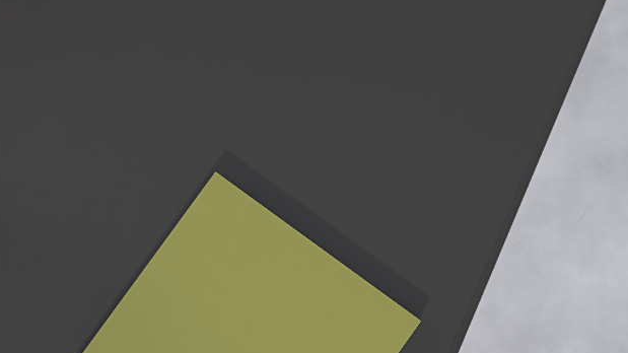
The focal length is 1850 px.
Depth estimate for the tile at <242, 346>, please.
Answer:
Estimated at 34.1 cm.
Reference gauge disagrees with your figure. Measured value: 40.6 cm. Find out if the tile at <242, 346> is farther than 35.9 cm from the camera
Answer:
yes
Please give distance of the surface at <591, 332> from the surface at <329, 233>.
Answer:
Straight line: 110.9 cm.
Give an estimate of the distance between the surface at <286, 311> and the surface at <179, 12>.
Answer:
I get 7.2 cm.
